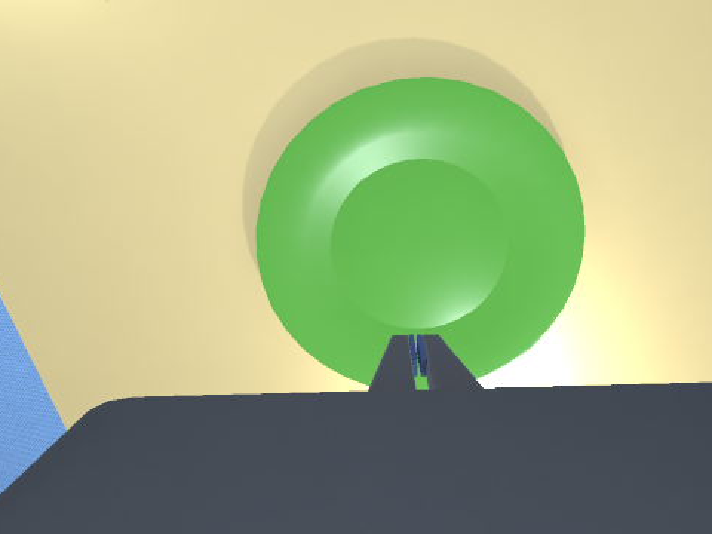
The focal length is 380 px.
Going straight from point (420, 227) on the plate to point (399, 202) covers 2.7 cm.
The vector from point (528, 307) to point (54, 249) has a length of 40 cm.
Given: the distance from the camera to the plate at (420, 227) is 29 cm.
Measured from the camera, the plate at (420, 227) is 29 cm away.
